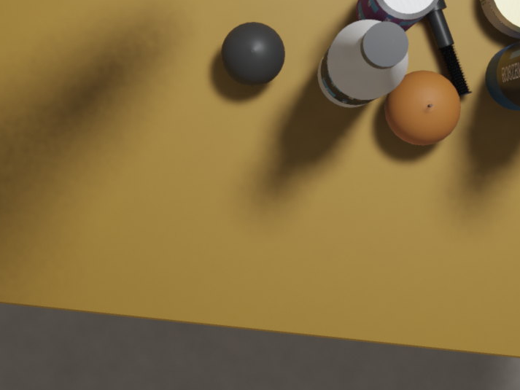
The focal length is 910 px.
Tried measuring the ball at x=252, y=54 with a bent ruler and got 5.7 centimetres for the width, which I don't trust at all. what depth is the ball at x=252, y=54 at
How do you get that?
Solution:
Real span ~ 5.5 cm
Endpoints: (221, 54), (284, 54)
Span in the image = 284 - 221 = 63 px
Distance = focal length * real span / span in the image = 910 * 5.5 / 63 = 79.4 cm
